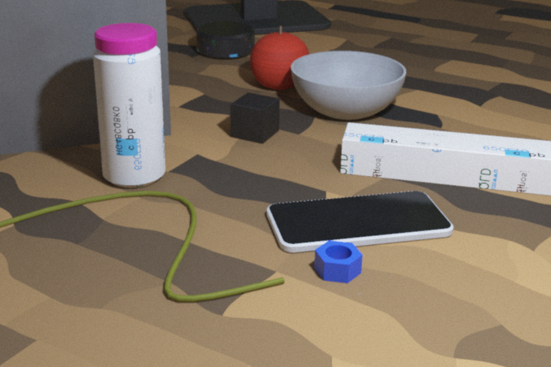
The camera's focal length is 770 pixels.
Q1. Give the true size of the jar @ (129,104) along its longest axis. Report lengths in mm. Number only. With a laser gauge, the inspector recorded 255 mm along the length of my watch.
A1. 154

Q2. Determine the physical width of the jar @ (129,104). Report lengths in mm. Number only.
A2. 59

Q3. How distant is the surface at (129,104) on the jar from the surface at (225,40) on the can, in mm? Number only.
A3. 403

